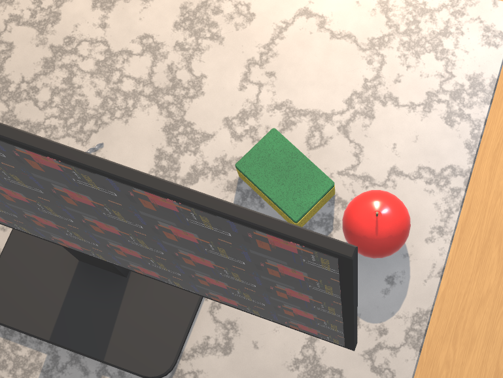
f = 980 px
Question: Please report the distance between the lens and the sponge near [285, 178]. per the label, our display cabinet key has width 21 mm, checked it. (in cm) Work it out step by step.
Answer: True span ≈ 6.4 cm
Endpoints: (264, 200), (306, 156)
Span in the image = √((306 - 264)² + (200 - 156)²) = 61 px
Depth = focal length × true span / span in the image = 980 × 6.4 / 61 = 102.8 cm
